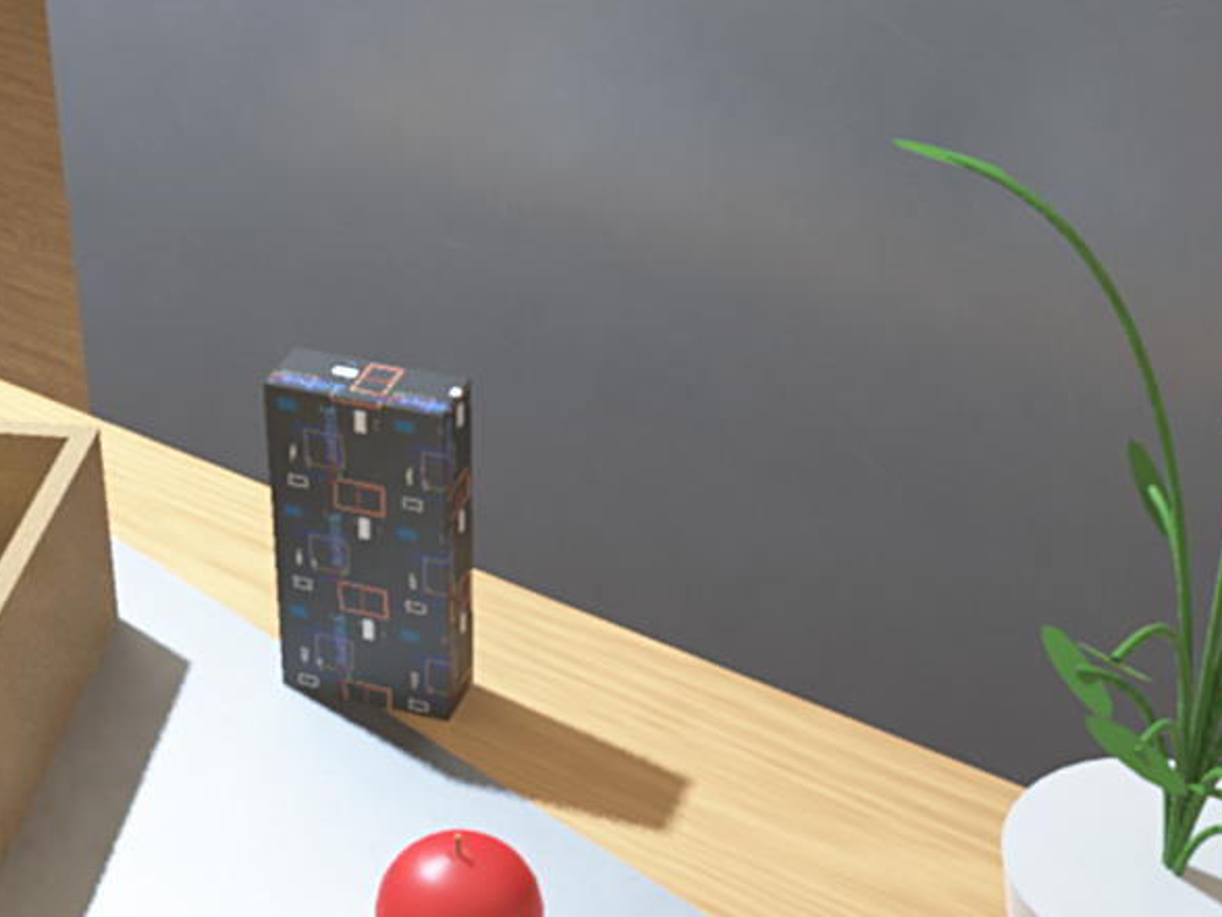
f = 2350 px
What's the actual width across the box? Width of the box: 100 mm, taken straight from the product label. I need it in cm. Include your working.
Real size = 10.0 cm (your figure)
There's nothing to calculate: the width is 10.0 cm.
